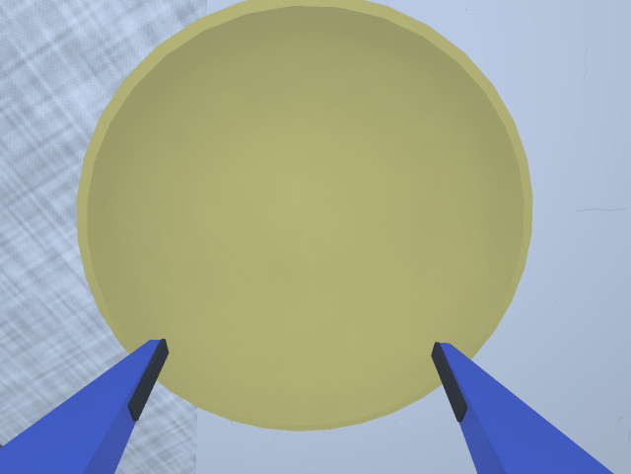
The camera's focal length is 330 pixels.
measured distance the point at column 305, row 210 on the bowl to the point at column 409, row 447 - 16 cm
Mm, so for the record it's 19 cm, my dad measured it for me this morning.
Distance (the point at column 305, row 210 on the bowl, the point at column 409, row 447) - 19 cm
